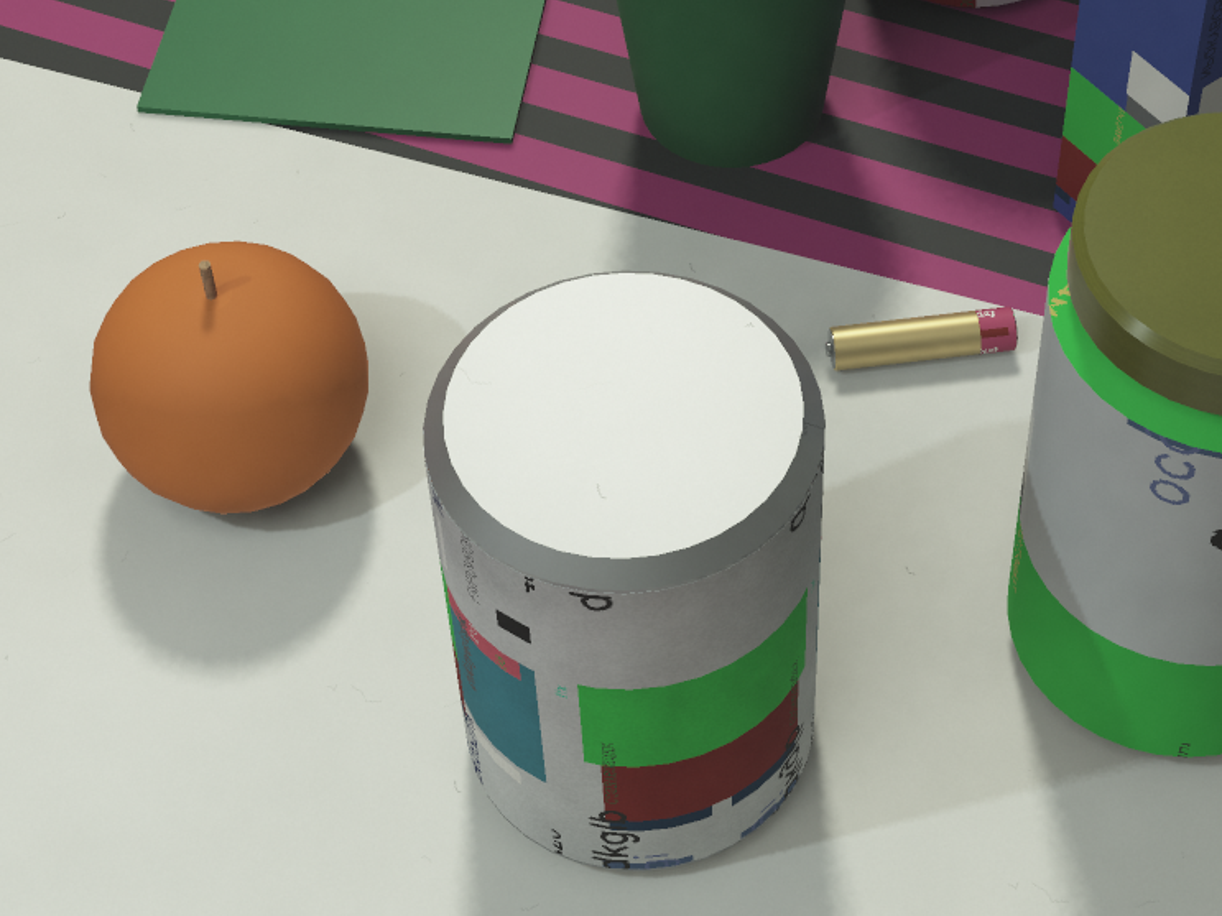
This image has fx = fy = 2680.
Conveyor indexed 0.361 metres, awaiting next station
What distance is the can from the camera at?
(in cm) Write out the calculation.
Actual size ≈ 7.0 cm
Edge pixels: (441, 571), (819, 571)
Apparent size = 819 - 441 = 378 px
Distance from the camera = focal length × actual size / apparent size = 2680 × 7.0 / 378 = 49.6 cm
